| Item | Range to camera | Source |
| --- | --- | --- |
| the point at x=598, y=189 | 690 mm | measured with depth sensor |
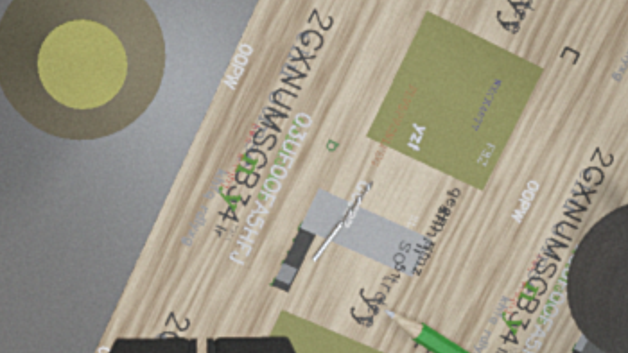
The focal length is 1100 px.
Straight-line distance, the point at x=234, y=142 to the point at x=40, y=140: 111 mm.
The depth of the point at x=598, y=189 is 690 mm.
